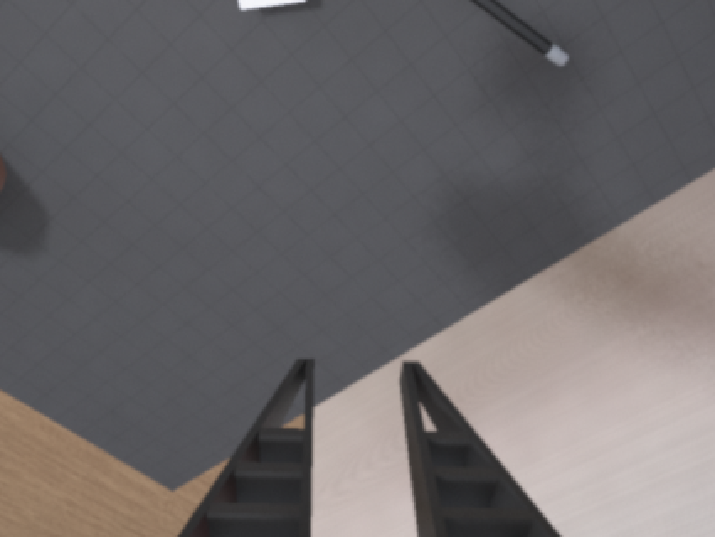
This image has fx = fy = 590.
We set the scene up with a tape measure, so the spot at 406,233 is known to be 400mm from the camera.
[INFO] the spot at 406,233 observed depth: 400mm.
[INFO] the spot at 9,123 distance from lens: 338mm.
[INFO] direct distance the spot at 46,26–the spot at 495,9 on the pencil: 241mm.
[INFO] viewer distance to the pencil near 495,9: 315mm.
